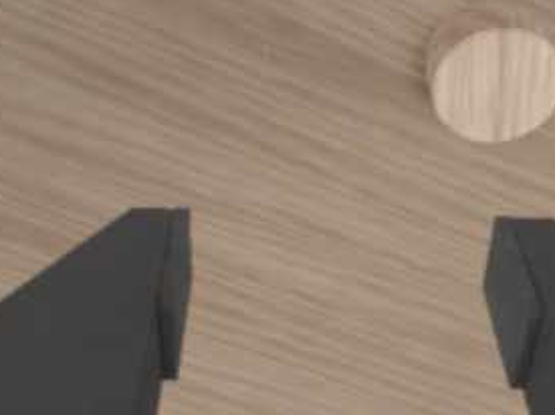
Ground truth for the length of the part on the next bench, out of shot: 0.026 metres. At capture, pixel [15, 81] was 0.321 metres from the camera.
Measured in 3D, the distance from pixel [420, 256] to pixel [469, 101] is 0.086 metres.
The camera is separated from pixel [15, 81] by 0.321 metres.
